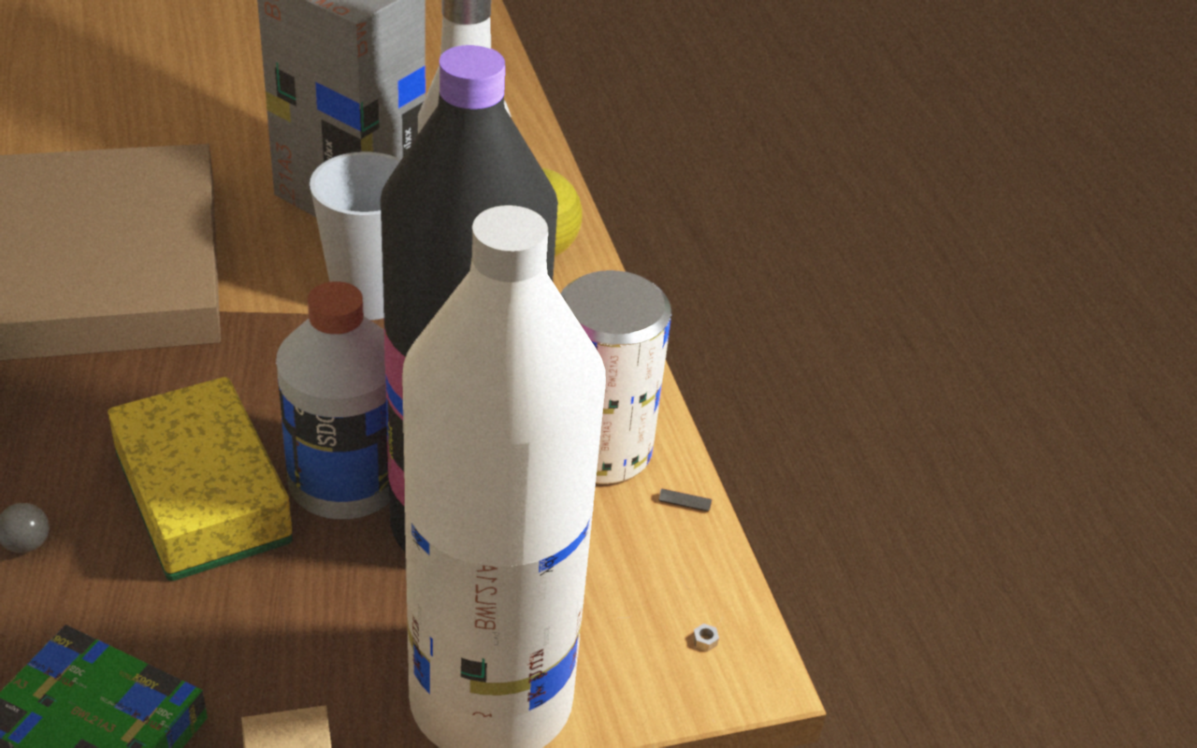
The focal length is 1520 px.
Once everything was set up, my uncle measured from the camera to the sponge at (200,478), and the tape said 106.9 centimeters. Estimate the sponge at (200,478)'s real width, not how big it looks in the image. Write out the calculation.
Depth = 106.9 cm (given)
Edges: (136, 501), (264, 450)
Apparent size = √((264 - 136)² + (501 - 450)²) = 138 px
True size = depth · apparent size / focal length = 106.9 · 138 / 1520 = 9.7 cm
